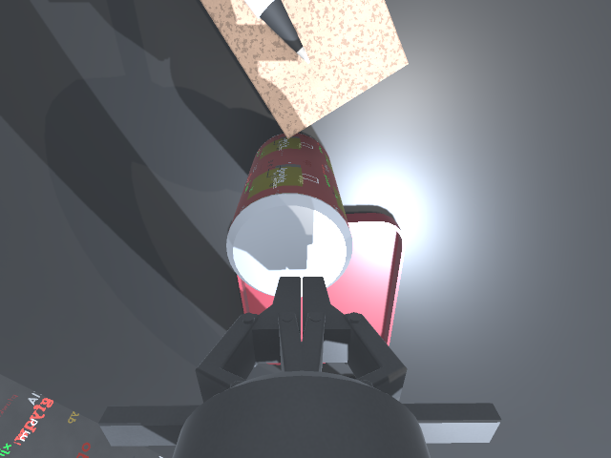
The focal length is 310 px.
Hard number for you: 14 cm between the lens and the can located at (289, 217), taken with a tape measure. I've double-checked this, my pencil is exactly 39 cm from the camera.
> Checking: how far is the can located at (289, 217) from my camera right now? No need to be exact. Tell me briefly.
14 cm, going by the figure you gave.
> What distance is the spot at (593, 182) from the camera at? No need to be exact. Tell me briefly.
26 cm from the camera.
